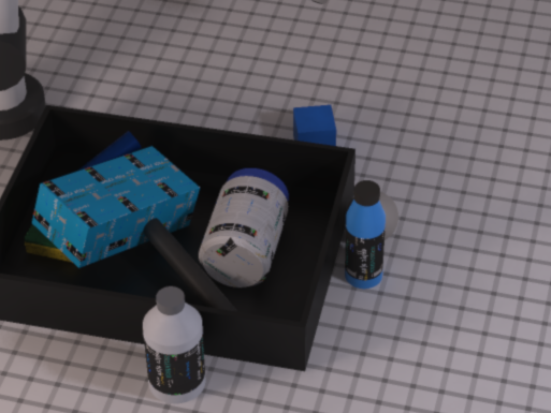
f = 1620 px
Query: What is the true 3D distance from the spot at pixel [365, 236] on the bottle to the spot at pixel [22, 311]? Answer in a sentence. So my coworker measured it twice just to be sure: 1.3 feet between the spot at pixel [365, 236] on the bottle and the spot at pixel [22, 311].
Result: The Euclidean distance from the spot at pixel [365, 236] on the bottle to the spot at pixel [22, 311] measures 1.3 feet.
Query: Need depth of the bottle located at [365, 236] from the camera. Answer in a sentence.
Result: Measured from the camera, the bottle located at [365, 236] is 6 feet away.
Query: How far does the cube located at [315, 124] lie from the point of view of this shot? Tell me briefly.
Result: The cube located at [315, 124] sits 6.6 feet from the camera.
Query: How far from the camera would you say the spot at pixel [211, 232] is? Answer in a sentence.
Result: Measured from the camera, the spot at pixel [211, 232] is 6 feet away.
